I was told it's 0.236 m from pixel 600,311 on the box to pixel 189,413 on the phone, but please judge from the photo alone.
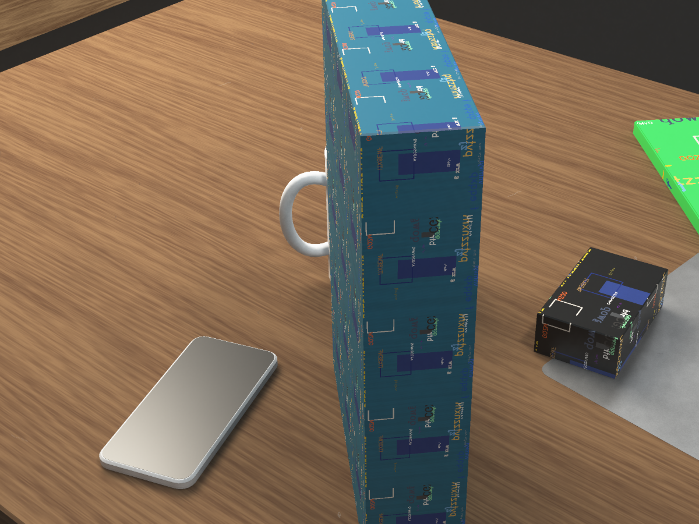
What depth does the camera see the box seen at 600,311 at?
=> 0.824 m
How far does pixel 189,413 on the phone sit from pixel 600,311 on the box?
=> 0.296 m
